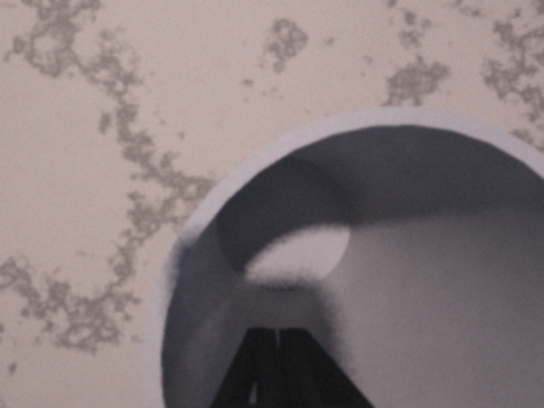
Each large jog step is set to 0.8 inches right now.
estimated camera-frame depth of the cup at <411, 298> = 6 inches.
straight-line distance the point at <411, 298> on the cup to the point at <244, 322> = 2 inches.
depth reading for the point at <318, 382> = 3.7 inches.
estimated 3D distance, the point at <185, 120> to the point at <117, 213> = 1.8 inches.
